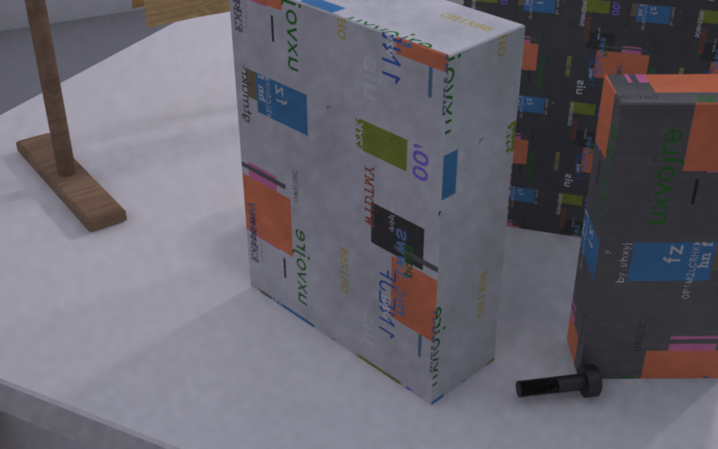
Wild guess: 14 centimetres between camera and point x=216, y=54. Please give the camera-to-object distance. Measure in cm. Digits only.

102

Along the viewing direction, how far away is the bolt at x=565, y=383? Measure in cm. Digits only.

55

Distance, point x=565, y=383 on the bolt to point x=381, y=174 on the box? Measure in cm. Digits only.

17

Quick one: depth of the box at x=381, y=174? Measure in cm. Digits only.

51

